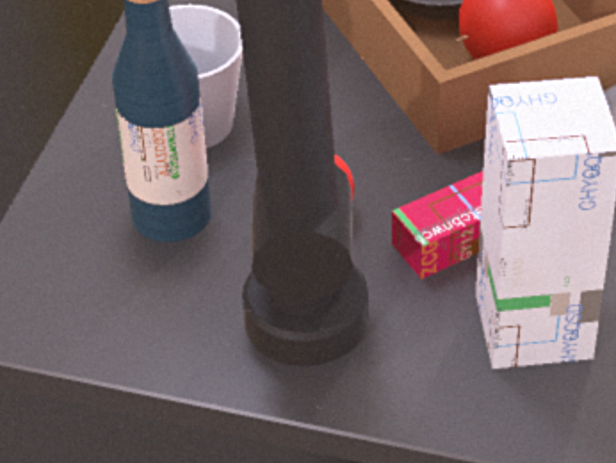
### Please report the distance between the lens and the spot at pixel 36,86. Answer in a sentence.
The camera sees the spot at pixel 36,86 at a depth of 2558 mm.

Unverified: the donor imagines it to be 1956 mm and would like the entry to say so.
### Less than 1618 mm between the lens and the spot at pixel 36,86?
no

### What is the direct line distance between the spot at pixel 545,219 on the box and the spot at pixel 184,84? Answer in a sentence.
The vector from the spot at pixel 545,219 on the box to the spot at pixel 184,84 has a length of 275 mm.

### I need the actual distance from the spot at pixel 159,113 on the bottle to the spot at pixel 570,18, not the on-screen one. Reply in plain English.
Straight-line distance, the spot at pixel 159,113 on the bottle to the spot at pixel 570,18: 431 mm.

